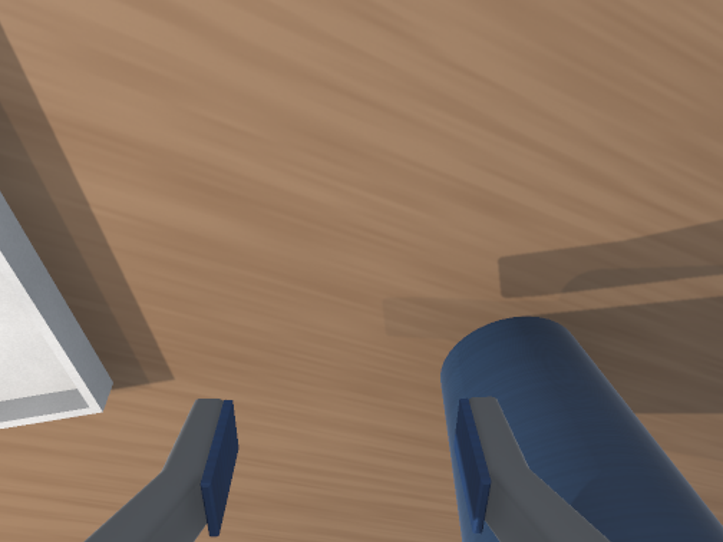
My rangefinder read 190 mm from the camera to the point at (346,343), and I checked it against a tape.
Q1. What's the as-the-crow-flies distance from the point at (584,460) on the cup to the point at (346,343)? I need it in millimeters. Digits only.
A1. 82

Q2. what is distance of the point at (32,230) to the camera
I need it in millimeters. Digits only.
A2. 152

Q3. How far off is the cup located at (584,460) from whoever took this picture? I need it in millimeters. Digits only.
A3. 139

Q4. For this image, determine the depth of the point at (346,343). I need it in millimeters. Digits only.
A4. 190

